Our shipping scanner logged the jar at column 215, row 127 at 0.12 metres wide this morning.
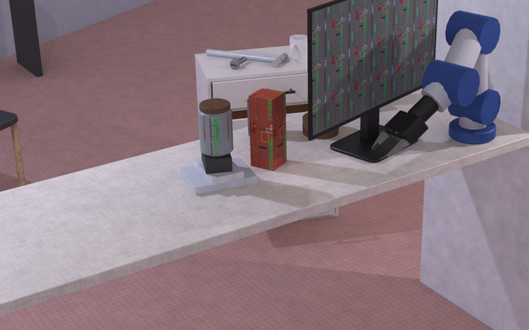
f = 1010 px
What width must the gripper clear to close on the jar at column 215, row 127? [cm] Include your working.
Physical span = 12.0 cm, as given
No estimate is needed, so the answer is 12.0 cm.
